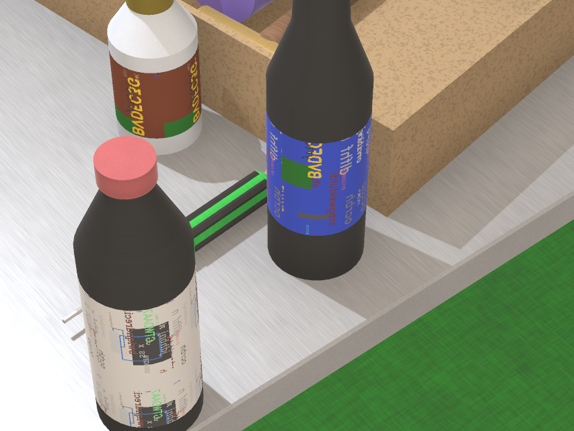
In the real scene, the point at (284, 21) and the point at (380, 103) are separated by 90 mm, point to point.
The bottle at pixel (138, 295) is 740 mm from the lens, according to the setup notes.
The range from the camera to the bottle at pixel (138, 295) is 740 mm.
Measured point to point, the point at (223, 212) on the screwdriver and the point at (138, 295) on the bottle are 191 mm apart.
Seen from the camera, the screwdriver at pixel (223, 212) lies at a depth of 924 mm.
